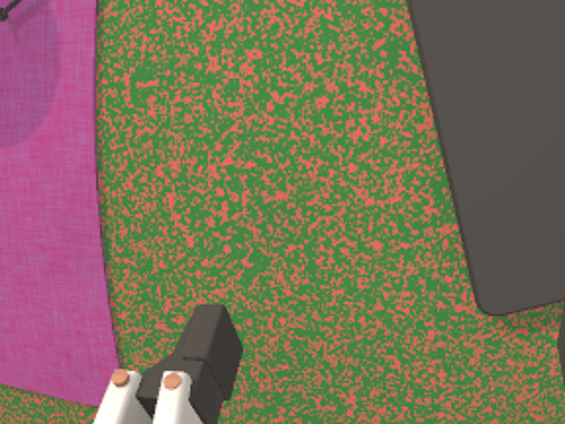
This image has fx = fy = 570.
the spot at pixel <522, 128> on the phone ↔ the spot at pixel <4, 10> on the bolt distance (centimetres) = 24.7
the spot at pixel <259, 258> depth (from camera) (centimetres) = 26.1
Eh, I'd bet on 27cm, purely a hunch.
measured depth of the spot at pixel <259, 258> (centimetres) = 26.1
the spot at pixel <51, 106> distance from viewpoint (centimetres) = 26.2
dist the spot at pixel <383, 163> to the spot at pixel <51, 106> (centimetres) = 16.1
